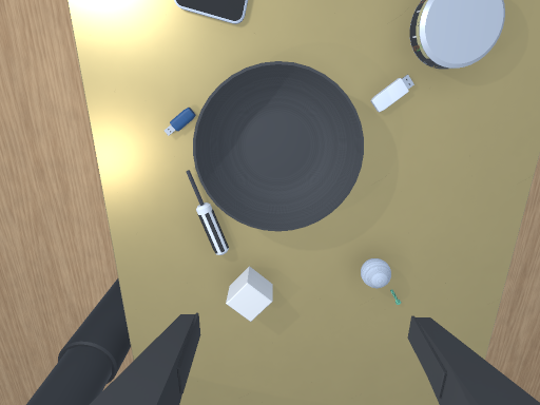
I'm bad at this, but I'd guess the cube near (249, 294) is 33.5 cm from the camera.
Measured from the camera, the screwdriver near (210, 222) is 43.3 cm away.
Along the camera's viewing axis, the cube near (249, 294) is 44.2 cm out.
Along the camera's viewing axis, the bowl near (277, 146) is 41.5 cm out.
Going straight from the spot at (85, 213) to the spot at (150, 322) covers 86.7 cm.
